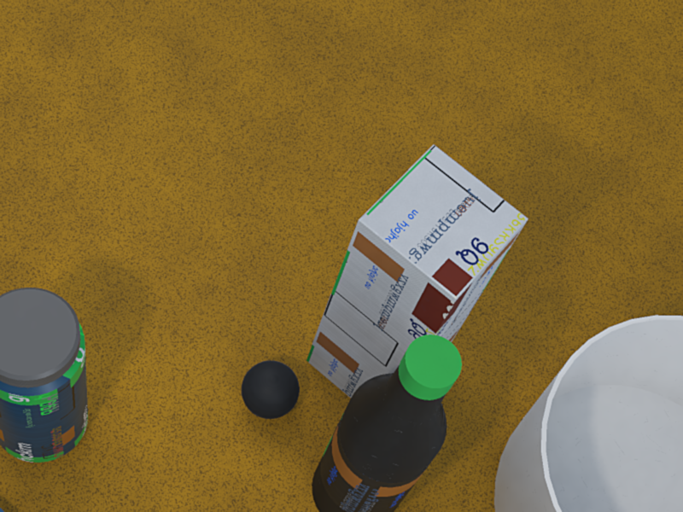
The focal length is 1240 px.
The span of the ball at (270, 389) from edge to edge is 3.9 centimetres.
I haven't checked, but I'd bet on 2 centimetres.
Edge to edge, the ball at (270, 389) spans 3.9 centimetres.
